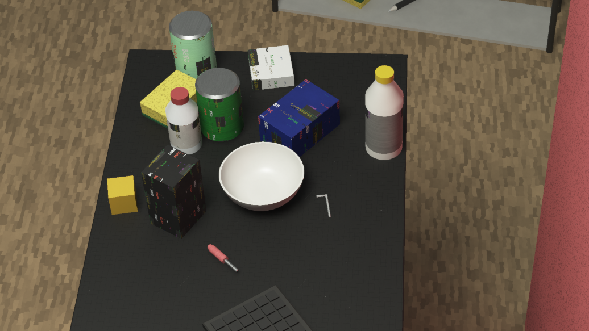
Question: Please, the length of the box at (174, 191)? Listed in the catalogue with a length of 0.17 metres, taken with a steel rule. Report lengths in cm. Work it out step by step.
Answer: Actual size ~ 17.0 cm (from the question)
So the length is 17.0 cm.
